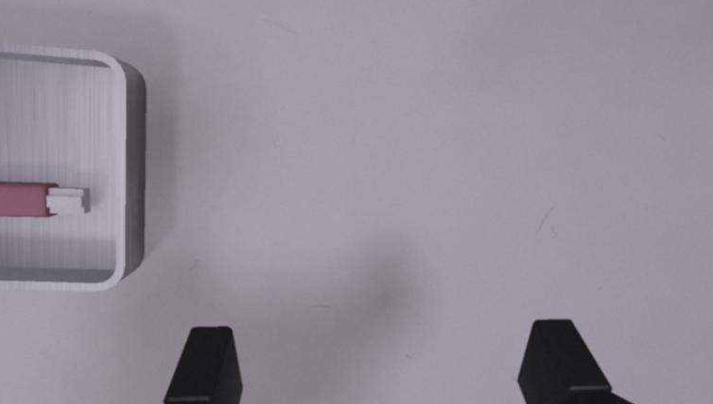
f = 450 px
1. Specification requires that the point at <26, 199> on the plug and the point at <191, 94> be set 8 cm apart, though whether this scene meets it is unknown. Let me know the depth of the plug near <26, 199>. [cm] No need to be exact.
21 cm
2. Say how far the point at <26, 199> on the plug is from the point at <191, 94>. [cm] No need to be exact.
9 cm
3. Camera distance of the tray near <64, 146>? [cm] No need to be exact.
22 cm
